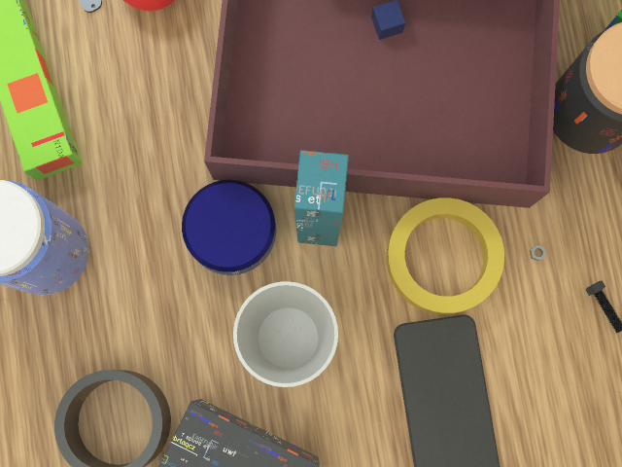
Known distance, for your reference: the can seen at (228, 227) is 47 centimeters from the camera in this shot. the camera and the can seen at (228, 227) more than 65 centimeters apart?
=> No
